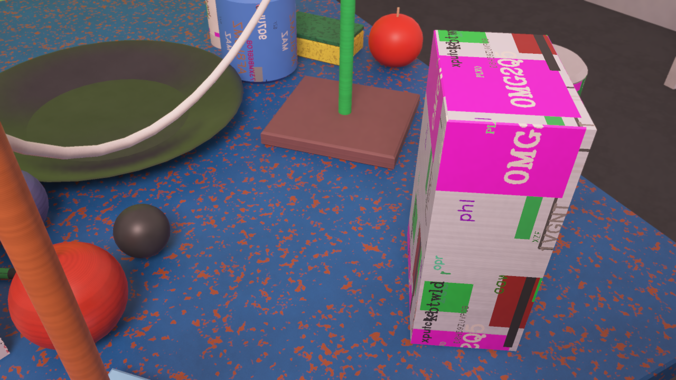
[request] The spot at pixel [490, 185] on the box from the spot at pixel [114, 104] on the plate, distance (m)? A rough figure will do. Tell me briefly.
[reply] The distance is about 0.44 m.
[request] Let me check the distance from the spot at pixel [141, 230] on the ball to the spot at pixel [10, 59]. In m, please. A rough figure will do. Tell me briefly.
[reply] ~0.41 m
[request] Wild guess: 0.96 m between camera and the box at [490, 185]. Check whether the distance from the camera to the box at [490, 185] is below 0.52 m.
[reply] yes
